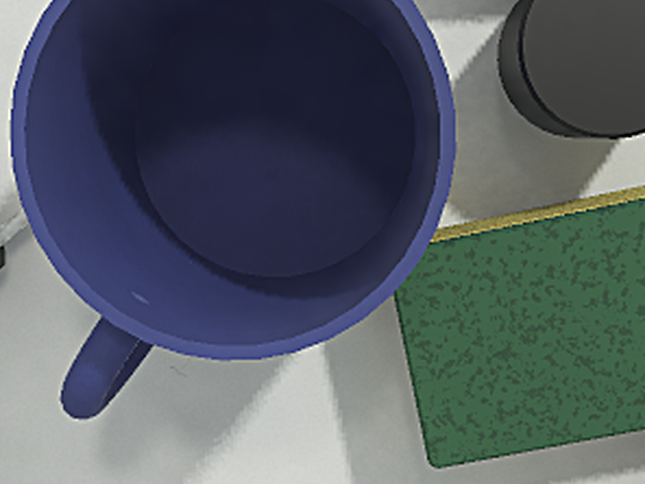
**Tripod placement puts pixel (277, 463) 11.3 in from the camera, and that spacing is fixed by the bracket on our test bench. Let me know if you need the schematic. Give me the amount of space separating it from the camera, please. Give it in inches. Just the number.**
11.3

